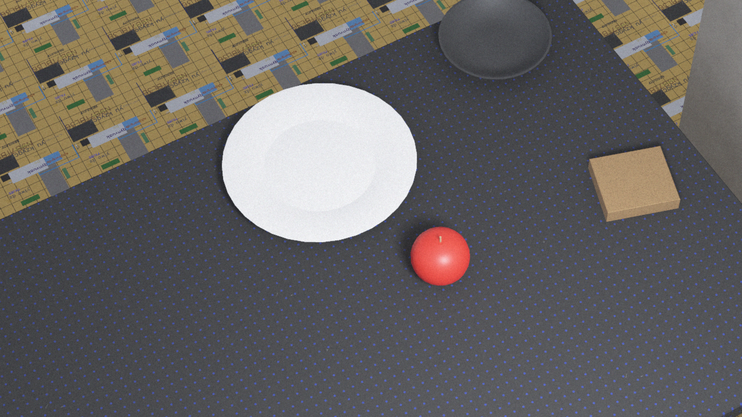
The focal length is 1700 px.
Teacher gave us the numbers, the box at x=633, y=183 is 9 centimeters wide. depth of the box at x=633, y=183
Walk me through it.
Real span ≈ 9.0 cm, as given
Opposite edges: (596, 190), (671, 176)
Span in the image = √((671 - 596)² + (190 - 176)²) = 76 px
Depth = focal length × real span / span in the image = 1700 × 9.0 / 76 = 201.3 cm
